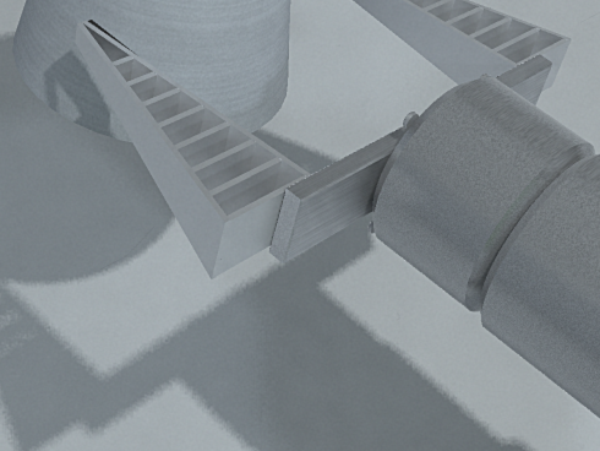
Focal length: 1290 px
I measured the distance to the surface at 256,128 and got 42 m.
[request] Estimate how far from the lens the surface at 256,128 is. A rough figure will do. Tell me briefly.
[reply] It looks closer to 42 centimetres, so I'd double-check that 42 m.
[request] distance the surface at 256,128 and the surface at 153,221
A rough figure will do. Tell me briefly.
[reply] Straight line: 15 centimetres.
